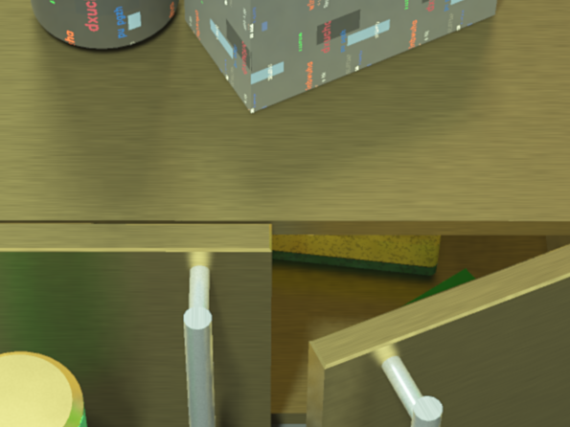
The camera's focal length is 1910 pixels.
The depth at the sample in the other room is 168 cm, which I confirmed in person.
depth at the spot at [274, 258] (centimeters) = 94
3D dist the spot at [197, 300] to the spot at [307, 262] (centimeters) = 19
